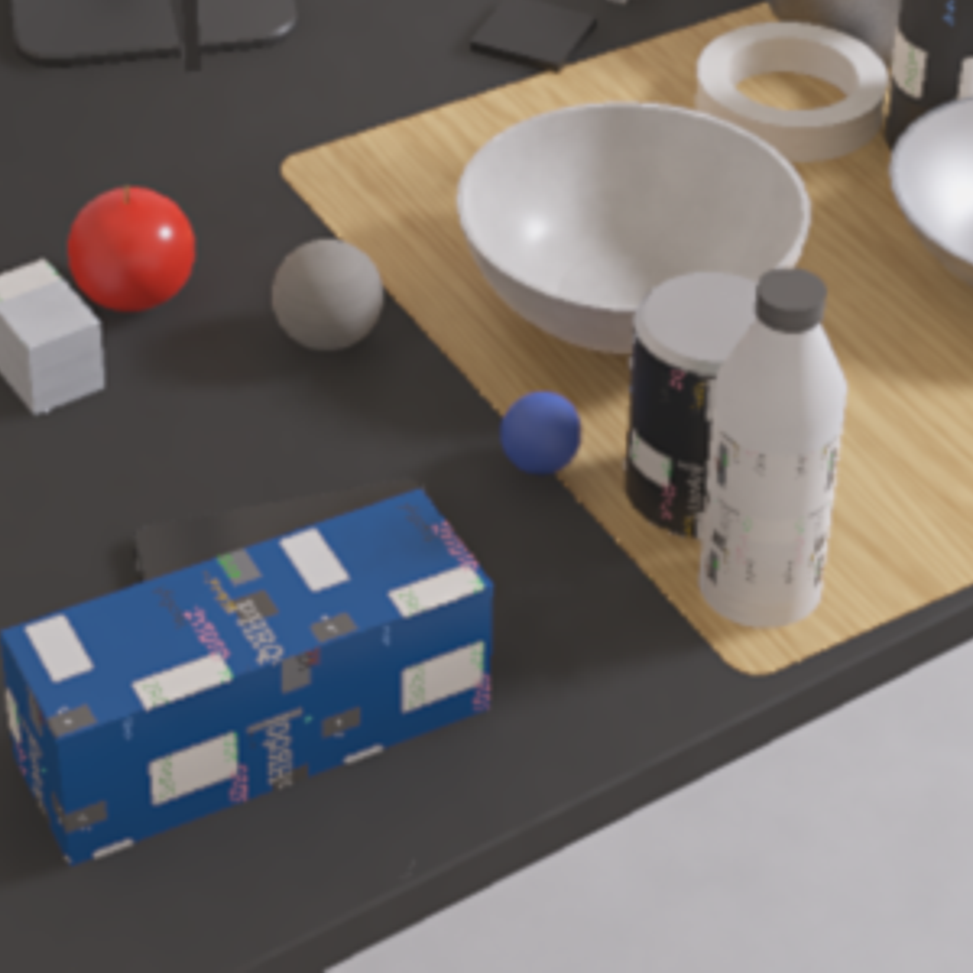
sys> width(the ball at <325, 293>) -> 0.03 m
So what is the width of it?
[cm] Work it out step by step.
True size ≈ 3.0 cm (given)
There's nothing to calculate: the width is 3.0 cm.
